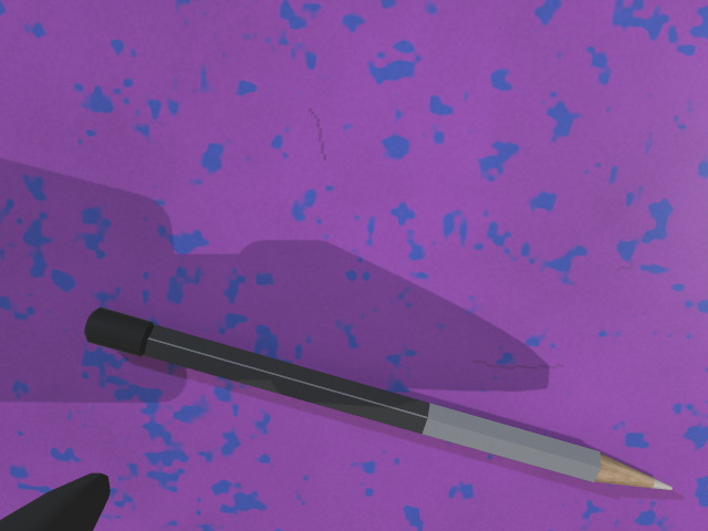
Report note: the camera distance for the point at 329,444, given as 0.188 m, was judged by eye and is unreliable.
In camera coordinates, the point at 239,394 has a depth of 0.157 m.
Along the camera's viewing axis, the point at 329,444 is 0.159 m out.
